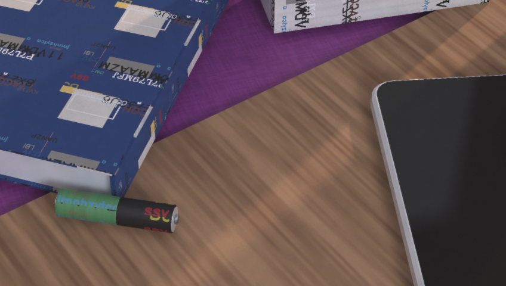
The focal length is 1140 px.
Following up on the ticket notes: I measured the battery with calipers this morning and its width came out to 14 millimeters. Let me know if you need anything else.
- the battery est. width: 14 millimeters.
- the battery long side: 62 millimeters.
